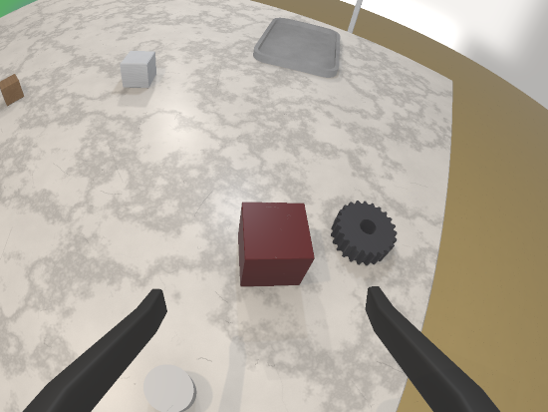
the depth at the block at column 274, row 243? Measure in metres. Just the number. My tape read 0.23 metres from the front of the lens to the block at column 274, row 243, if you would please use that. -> 0.23
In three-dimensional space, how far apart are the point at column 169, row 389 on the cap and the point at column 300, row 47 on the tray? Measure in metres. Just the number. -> 0.586
